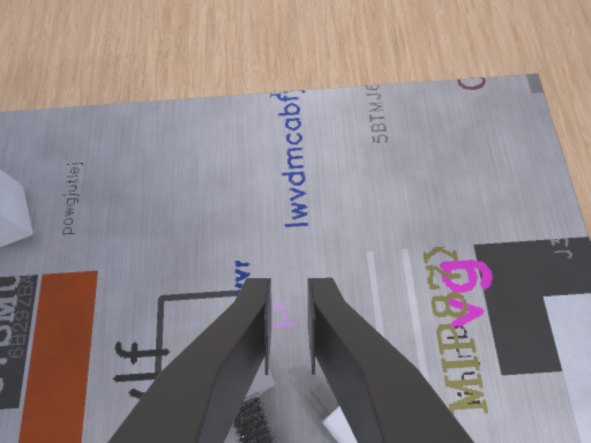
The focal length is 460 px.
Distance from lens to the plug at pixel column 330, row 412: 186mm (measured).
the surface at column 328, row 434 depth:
192mm.
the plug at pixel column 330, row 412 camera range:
186mm.
